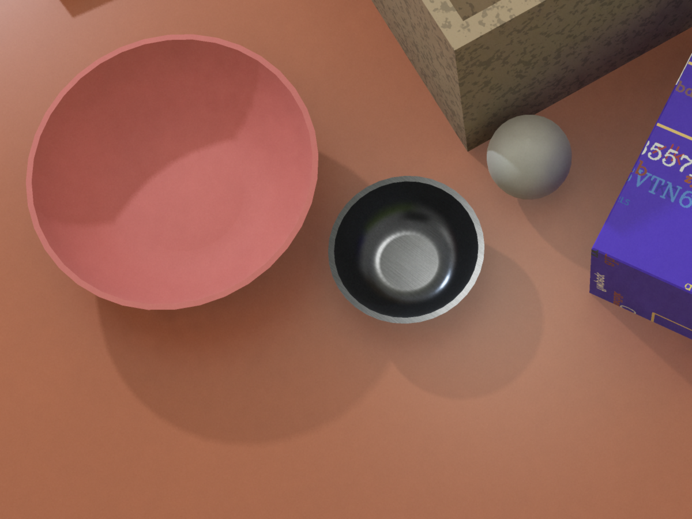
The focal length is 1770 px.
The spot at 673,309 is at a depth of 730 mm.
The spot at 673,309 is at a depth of 730 mm.
